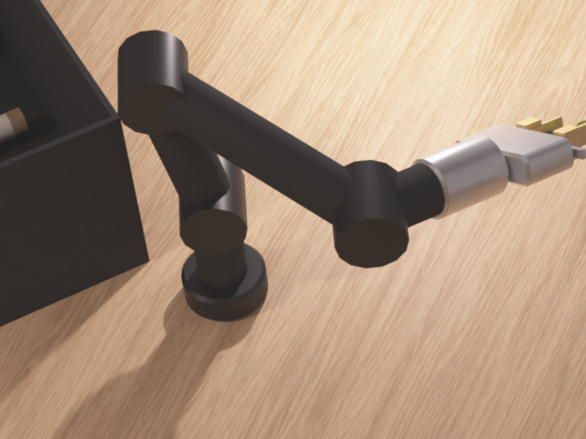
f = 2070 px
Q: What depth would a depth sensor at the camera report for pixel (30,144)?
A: About 2.38 metres.
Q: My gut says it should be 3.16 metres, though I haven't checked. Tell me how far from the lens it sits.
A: About 2.38 metres.
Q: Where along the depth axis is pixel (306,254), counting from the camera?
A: About 2.23 metres.
